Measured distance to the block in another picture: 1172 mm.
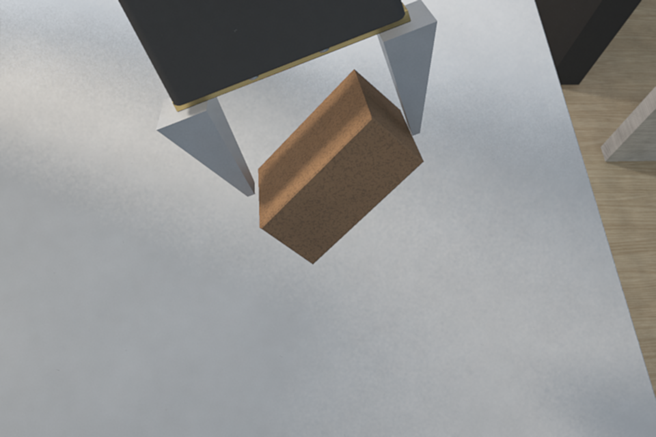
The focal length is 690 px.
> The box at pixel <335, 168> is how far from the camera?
321 mm.
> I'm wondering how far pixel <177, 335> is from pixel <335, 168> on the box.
226 mm.
